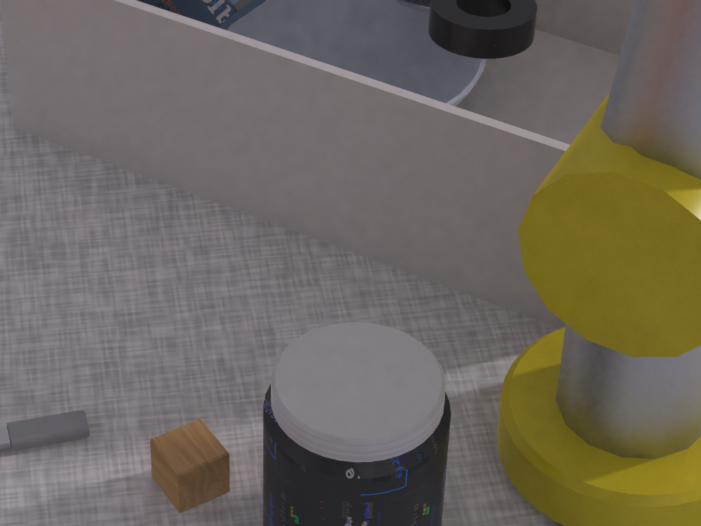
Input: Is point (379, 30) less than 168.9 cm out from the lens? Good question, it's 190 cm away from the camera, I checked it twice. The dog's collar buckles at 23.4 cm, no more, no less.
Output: no
